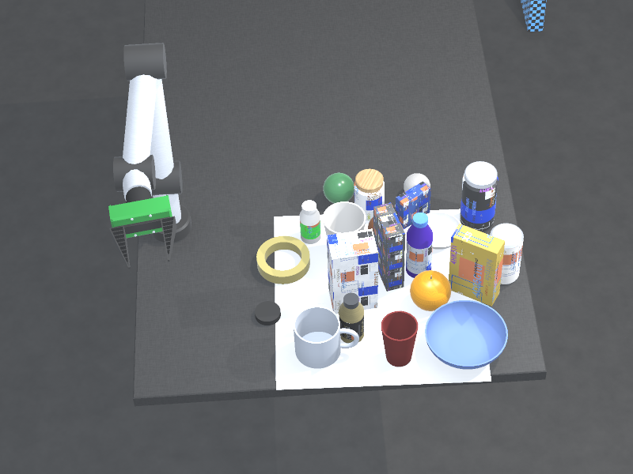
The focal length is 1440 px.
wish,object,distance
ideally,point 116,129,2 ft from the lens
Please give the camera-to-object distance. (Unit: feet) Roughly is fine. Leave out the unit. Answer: 15
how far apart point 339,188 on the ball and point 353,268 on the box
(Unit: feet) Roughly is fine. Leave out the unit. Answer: 1
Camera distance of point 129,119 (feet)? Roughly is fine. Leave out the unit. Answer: 9
